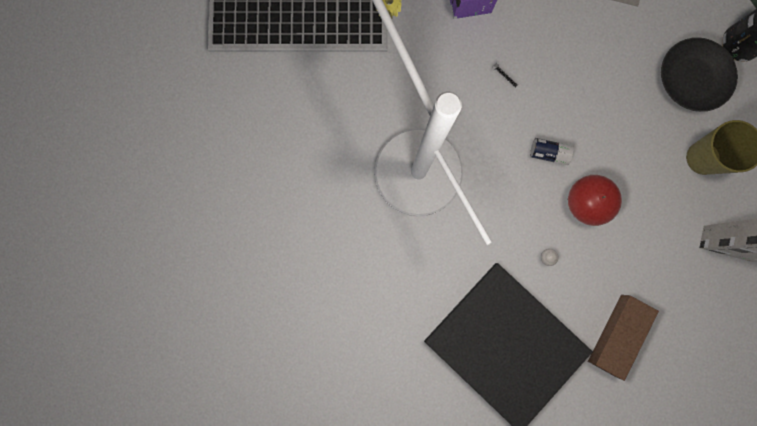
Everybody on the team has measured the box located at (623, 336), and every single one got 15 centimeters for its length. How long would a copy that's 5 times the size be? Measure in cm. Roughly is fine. 75 centimeters
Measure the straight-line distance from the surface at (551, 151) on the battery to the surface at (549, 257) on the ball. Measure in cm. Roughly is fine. 21 centimeters
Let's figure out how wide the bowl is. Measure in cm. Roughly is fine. 15 centimeters
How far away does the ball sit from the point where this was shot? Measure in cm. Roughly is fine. 131 centimeters
